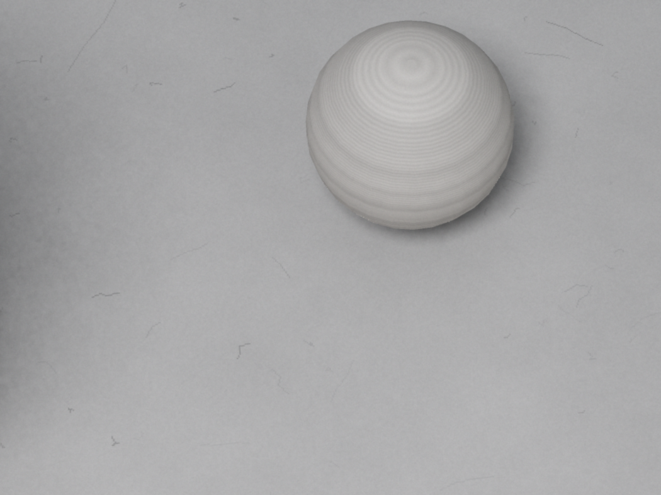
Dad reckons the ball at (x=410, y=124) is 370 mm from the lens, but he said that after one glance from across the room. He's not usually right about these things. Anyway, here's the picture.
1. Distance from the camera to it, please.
Roughly 387 mm from the viewpoint.
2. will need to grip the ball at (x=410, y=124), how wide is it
Close to 42 mm.
